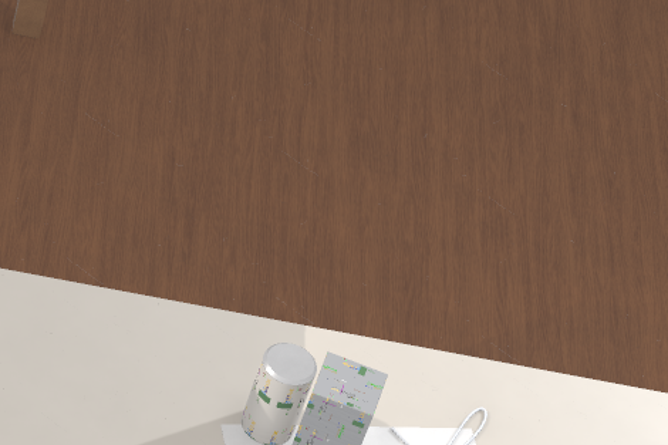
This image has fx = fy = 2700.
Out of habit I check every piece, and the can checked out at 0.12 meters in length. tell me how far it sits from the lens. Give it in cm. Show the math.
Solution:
Real size = 12.0 cm (your figure)
Opposite edges: (261, 443), (296, 345)
Size in pixels = sqrt((296 - 261)^2 + (443 - 345)^2) = 104 px
Distance = focal length * real size / size in pixels = 2700 * 12.0 / 104 = 311.5 cm
